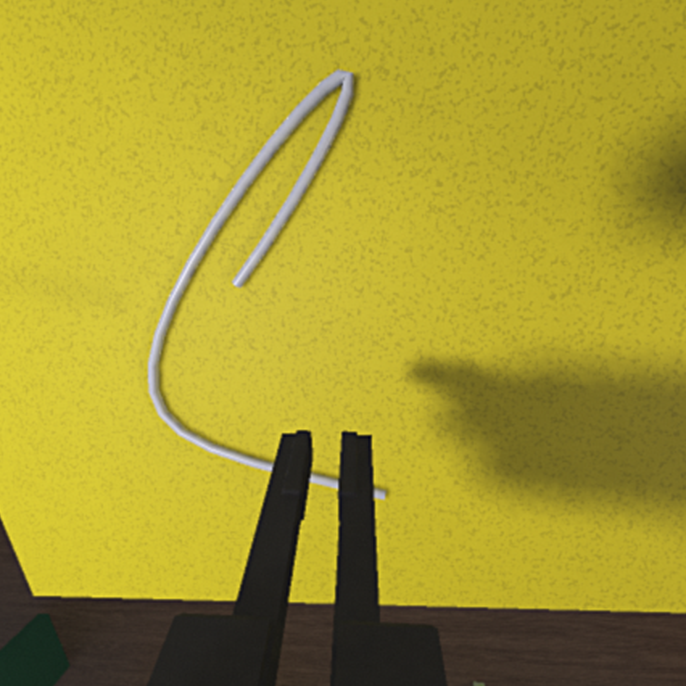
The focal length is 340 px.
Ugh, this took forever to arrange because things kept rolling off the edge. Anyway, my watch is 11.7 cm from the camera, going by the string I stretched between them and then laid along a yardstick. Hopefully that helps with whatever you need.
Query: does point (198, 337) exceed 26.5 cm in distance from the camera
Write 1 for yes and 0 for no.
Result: 0
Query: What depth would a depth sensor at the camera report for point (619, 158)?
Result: 15.7 cm
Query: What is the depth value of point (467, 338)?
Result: 18.2 cm
